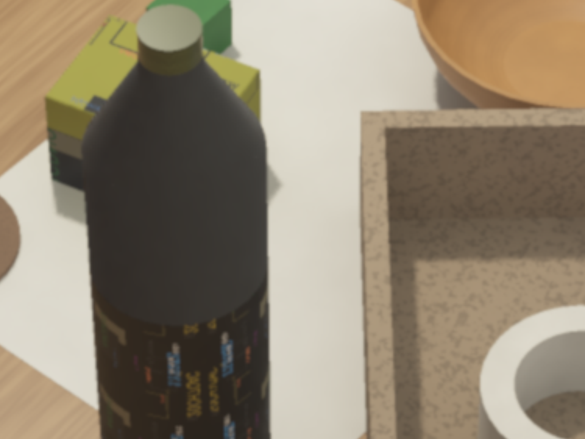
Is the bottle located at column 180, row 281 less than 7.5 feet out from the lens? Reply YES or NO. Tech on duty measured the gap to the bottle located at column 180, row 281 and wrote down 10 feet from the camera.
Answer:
NO.
